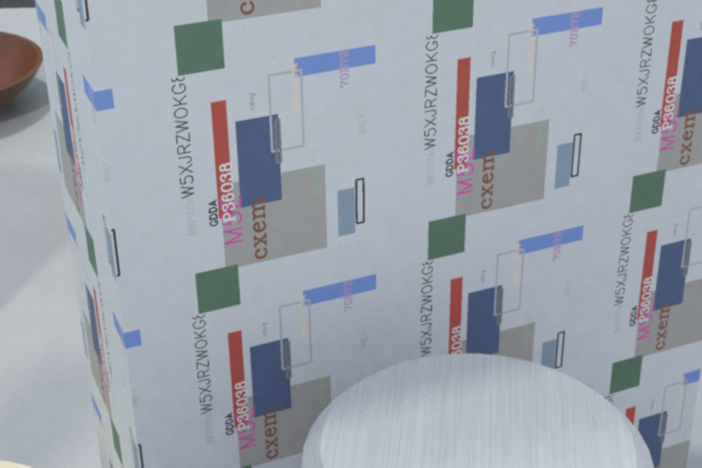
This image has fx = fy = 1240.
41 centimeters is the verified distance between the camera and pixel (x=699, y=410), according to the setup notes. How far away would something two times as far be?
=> 82 centimeters
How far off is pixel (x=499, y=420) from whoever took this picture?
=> About 24.5 centimeters
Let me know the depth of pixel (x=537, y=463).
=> About 23.4 centimeters
